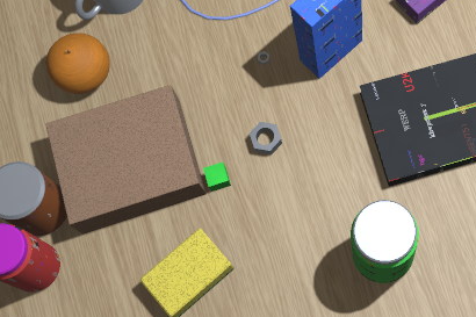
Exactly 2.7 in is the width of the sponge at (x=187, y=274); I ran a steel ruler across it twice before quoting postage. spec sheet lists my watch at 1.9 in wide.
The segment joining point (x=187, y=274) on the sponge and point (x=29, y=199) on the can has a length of 8.6 in.
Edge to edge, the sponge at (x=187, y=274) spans 2.7 in.
